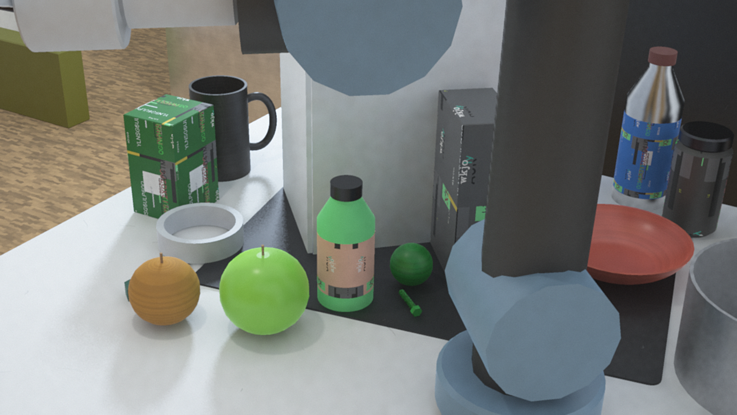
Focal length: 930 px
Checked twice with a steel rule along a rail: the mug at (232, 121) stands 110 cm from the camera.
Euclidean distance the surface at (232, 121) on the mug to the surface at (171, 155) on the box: 12.8 cm.
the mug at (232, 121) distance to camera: 110 cm.
